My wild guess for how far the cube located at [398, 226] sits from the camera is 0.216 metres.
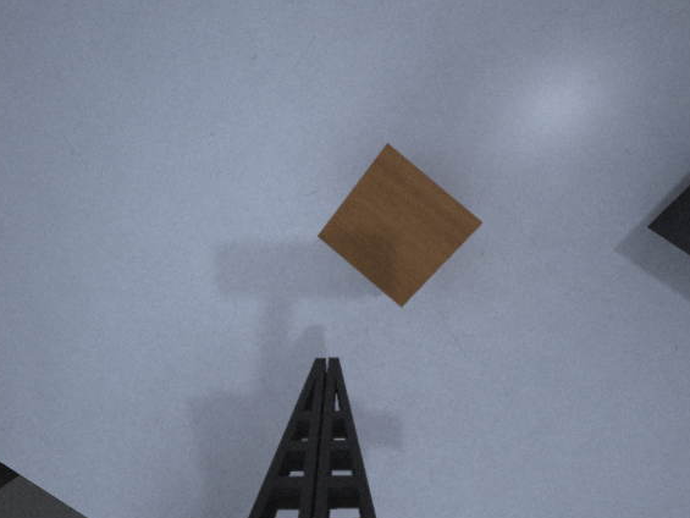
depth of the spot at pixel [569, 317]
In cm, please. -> 15.2
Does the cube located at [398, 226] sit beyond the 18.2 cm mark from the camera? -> no
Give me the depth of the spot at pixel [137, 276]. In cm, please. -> 21.8
